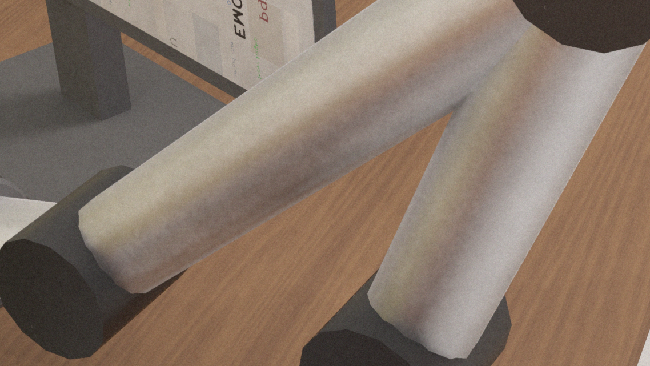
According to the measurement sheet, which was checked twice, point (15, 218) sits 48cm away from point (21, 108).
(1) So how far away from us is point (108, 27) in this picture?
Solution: The depth is 124cm.
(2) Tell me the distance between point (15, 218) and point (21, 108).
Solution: The stated value is 48cm.
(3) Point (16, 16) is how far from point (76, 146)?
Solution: 29.7cm
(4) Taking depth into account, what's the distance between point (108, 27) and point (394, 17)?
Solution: Straight line: 65.5cm.
